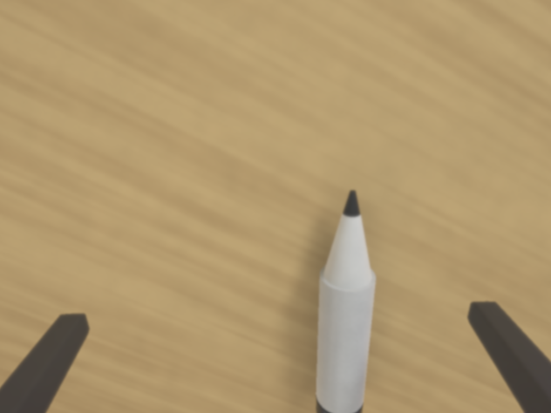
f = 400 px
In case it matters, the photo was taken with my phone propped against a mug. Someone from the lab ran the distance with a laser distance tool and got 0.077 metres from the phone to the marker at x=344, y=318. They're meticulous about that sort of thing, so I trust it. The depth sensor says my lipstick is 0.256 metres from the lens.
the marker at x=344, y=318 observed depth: 0.077 metres
